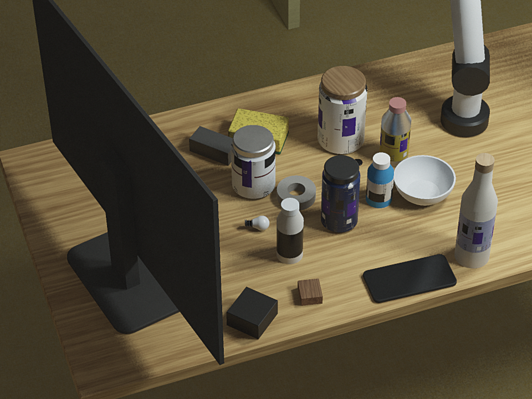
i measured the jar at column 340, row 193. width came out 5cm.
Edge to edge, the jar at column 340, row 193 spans 5cm.
